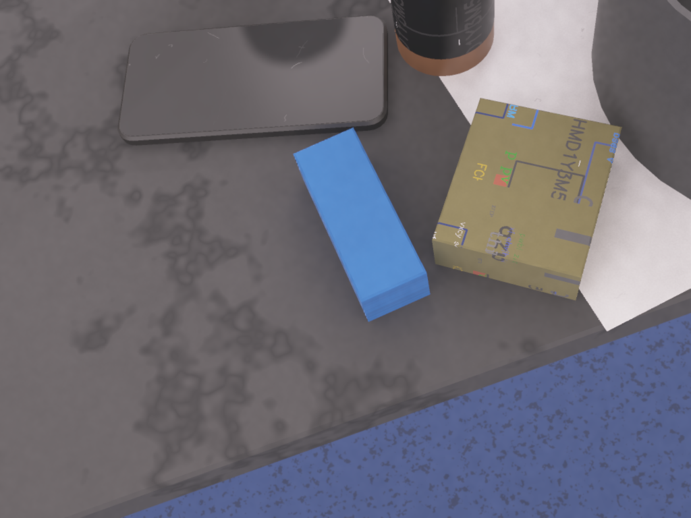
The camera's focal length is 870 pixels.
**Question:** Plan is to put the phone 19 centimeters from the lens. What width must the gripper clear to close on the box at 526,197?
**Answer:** approximately 6.8 centimeters

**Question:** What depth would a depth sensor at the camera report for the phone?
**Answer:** approximately 47.8 centimeters

